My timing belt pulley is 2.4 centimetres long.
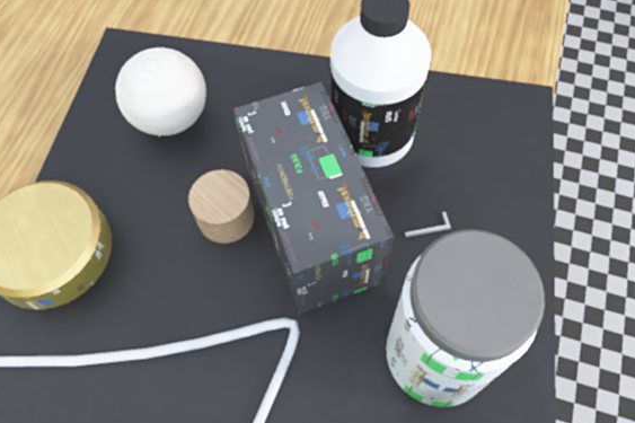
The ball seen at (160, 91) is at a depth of 44.3 centimetres.
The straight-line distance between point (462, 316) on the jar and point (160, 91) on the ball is 26.9 centimetres.
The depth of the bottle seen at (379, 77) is 39 centimetres.
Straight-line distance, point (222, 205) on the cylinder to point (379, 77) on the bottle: 13.9 centimetres.
